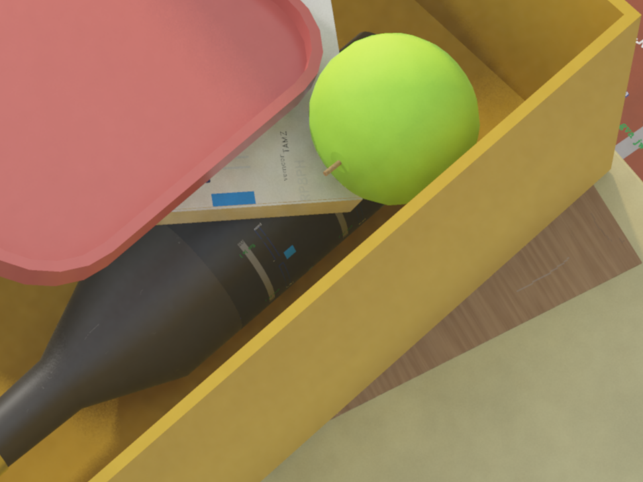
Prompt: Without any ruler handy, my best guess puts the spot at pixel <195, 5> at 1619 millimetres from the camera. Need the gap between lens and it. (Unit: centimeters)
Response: I'd say 123cm.

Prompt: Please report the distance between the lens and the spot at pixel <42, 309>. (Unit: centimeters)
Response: About 130.3cm from the camera.

